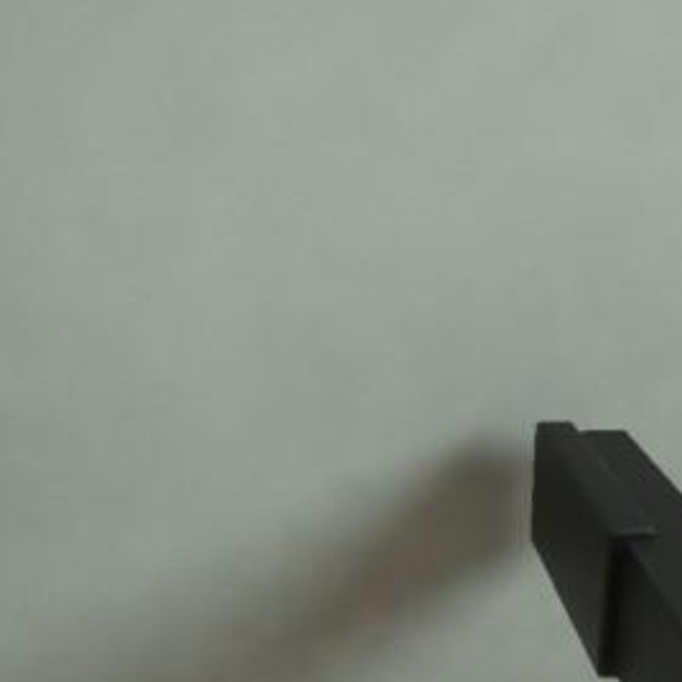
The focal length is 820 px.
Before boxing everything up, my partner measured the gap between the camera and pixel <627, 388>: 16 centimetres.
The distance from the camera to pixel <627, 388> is 16 centimetres.
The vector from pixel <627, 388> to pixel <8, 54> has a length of 12.6 centimetres.
